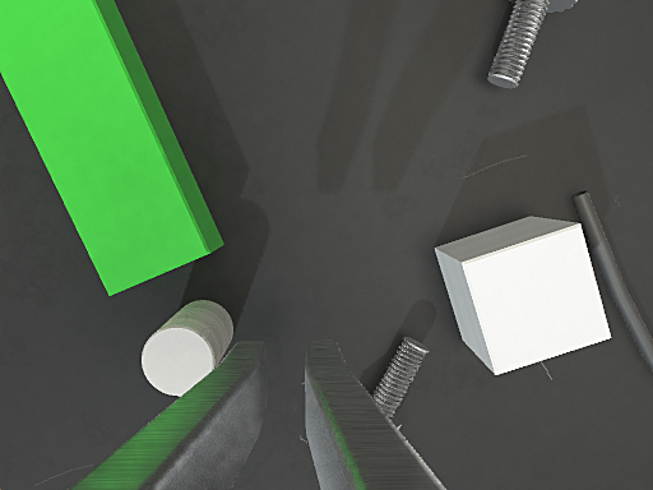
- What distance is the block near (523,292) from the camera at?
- Approx. 169 millimetres
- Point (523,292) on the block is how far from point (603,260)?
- Approx. 60 millimetres
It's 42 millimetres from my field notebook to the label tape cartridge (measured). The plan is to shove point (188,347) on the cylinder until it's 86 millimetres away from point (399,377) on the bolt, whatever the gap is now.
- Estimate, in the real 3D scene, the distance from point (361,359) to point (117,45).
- Approx. 152 millimetres
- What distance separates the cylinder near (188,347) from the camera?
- Approx. 171 millimetres
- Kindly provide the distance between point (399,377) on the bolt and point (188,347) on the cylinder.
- Approx. 83 millimetres
